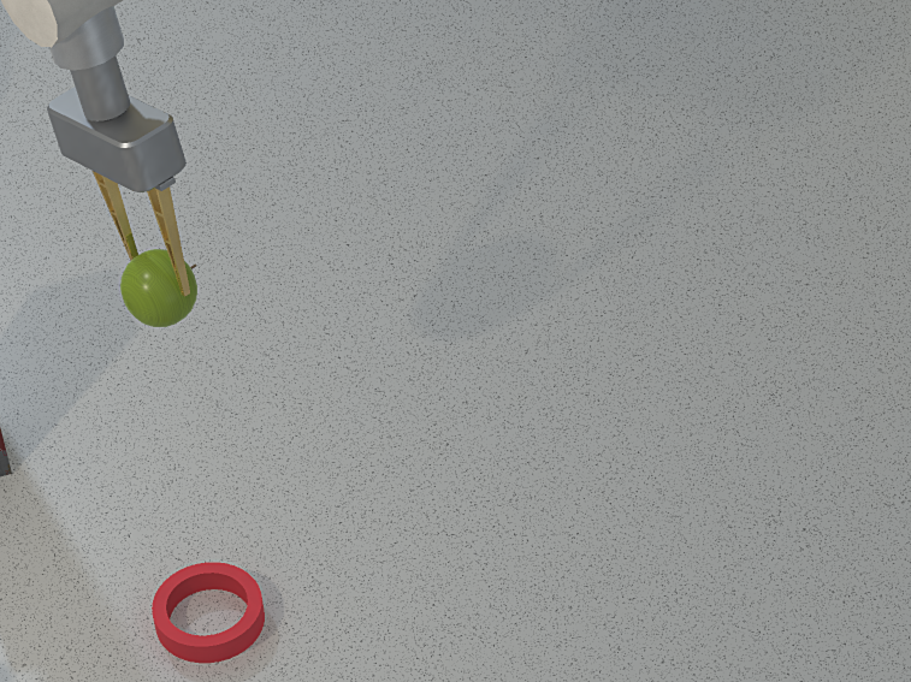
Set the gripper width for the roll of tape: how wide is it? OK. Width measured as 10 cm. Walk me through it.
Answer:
Physical size = 10.0 cm (from the question)
No estimate is needed, so the answer is 10.0 cm.
